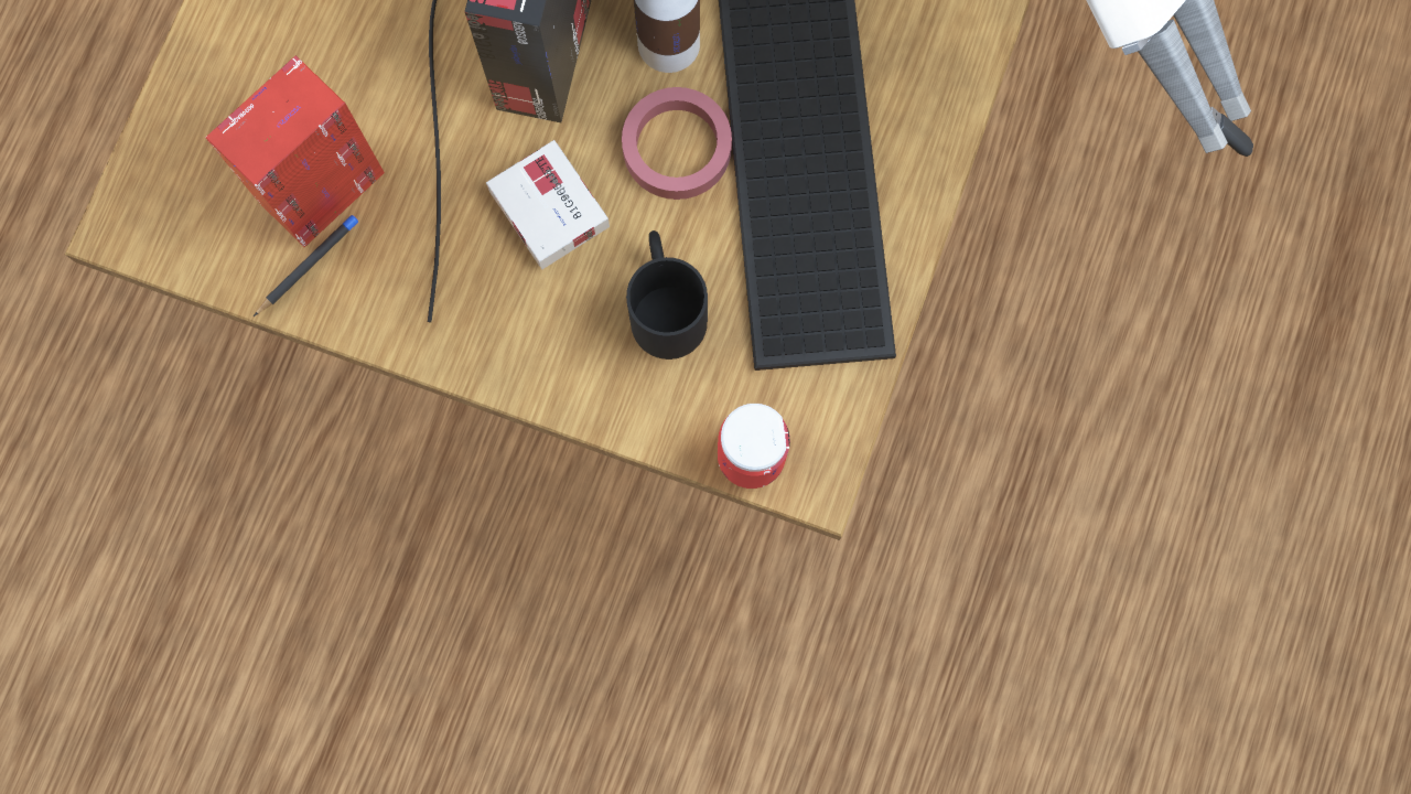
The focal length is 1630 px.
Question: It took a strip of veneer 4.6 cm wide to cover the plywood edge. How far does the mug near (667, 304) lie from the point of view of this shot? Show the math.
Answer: True size ≈ 7.5 cm
Endpoints: (626, 294), (707, 294)
Apparent size = 707 − 626 = 81 px
Depth = focal length × true size ÷ apparent size = 1630 × 7.5 ÷ 81 = 150.9 cm
